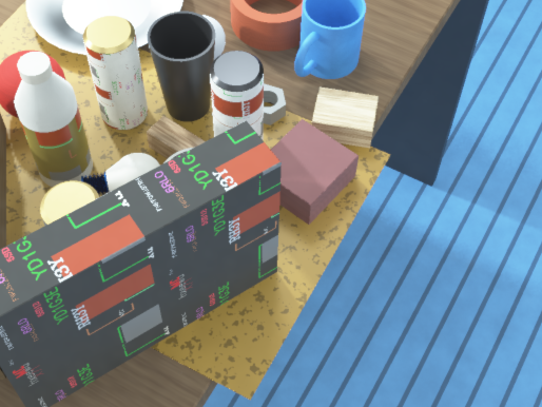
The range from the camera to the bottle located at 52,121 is 85.4 cm.
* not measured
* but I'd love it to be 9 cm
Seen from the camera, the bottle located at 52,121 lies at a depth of 85.4 cm.
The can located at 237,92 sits 85.8 cm from the camera.
